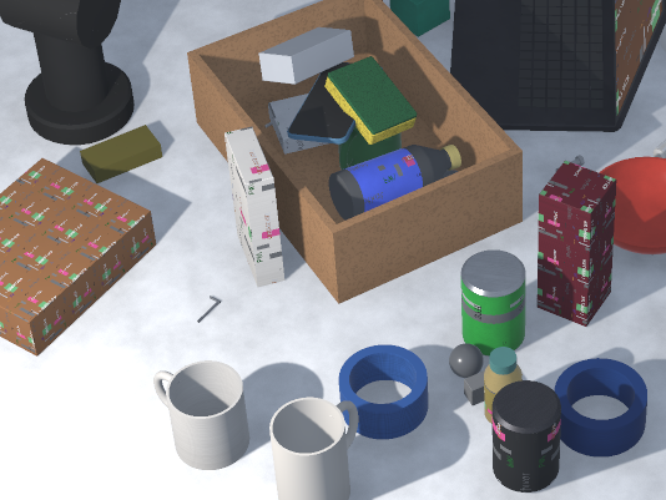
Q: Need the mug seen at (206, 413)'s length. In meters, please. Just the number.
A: 0.12
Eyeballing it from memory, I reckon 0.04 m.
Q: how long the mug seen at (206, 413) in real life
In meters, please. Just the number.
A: 0.12
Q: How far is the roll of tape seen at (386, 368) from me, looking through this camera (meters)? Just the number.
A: 2.39
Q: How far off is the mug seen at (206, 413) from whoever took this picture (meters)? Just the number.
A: 2.36
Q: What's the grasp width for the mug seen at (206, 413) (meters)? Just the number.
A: 0.08
